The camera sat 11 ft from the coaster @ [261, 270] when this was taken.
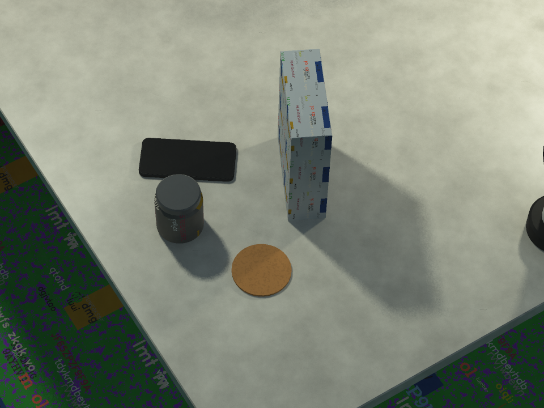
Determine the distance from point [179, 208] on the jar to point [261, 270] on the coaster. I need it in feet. 0.8
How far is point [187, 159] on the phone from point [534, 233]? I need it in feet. 2.6
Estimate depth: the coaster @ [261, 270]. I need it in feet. 11
